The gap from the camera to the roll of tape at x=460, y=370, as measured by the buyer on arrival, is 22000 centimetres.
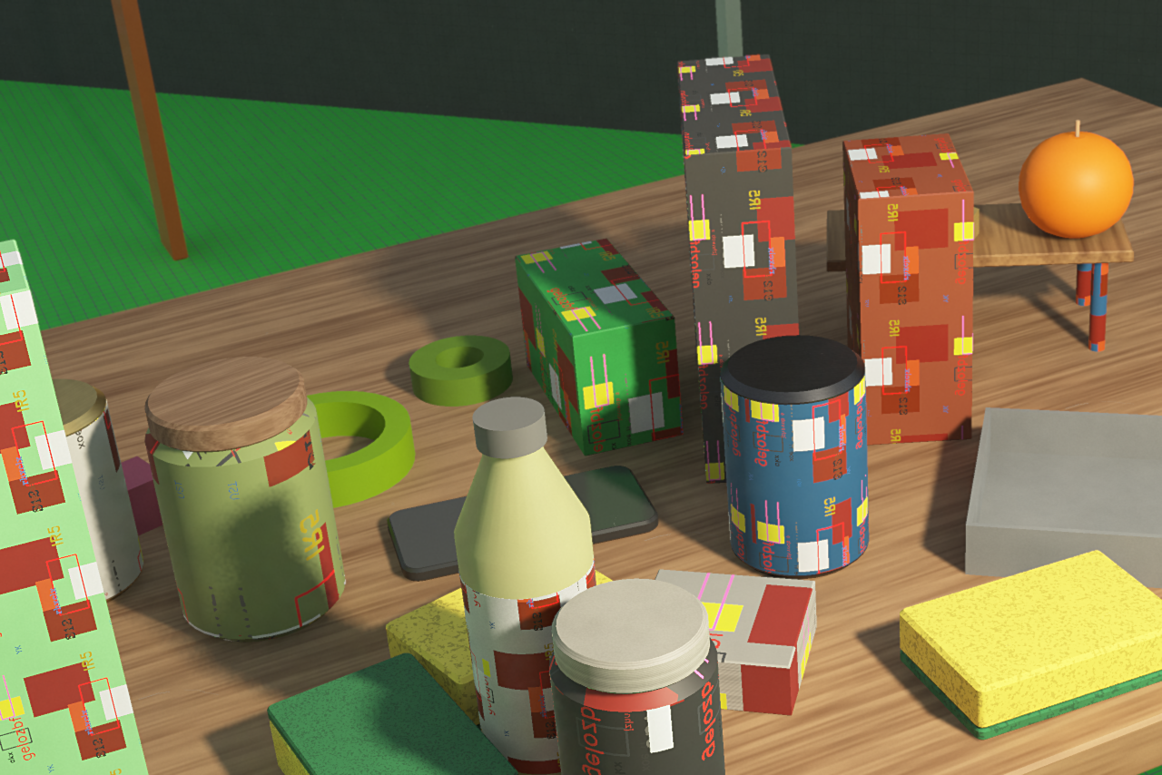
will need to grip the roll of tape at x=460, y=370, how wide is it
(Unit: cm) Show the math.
22000 centimetres can't be right, so I'll go by the picture.
Distance from the camera ≈ 117.2 cm
Opposite edges: (411, 377), (510, 364)
Span in pixels = sqrt((510 - 411)^2 + (377 - 364)^2) = 100 px
Focal length ≈ 1820 px
Real span = distance from the camera * span in pixels / focal length = 117.2 * 100 / 1820 = 6.4 cm
